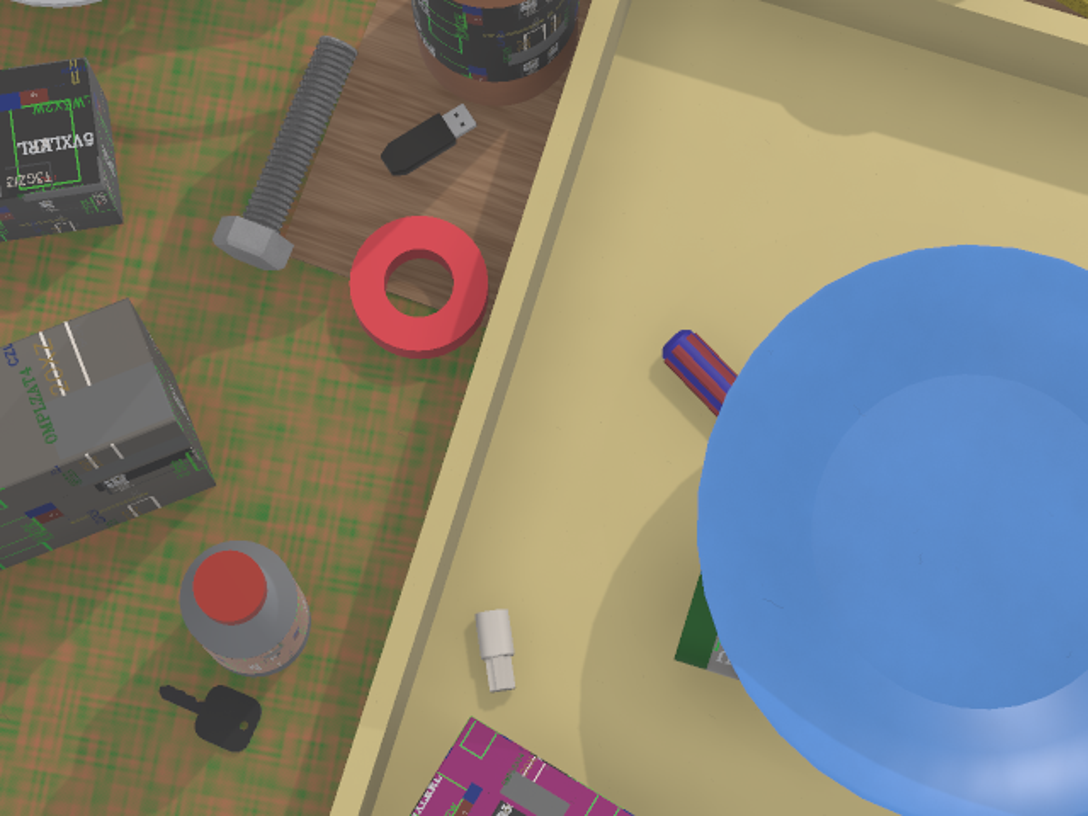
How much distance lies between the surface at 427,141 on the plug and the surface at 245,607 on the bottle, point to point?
0.27 metres
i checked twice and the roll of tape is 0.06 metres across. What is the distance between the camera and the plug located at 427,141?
1.48 metres
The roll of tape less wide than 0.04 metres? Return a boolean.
False
